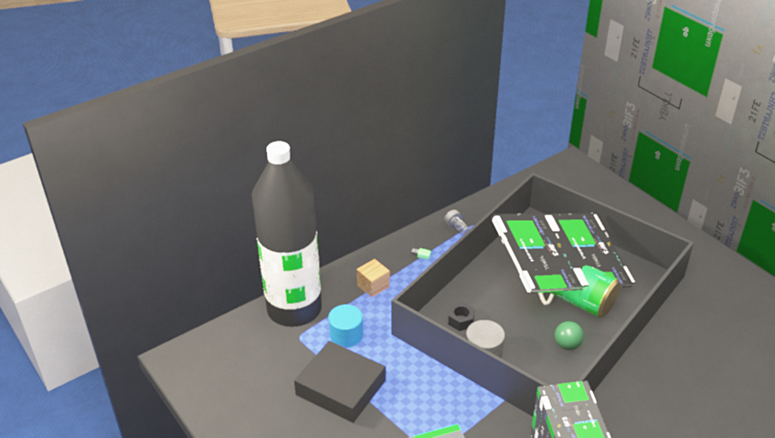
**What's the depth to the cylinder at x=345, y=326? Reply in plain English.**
Seen from the camera, the cylinder at x=345, y=326 lies at a depth of 1.37 meters.

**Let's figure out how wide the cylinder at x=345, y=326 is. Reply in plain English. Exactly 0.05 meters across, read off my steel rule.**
For the cylinder at x=345, y=326, the width is 0.05 meters.

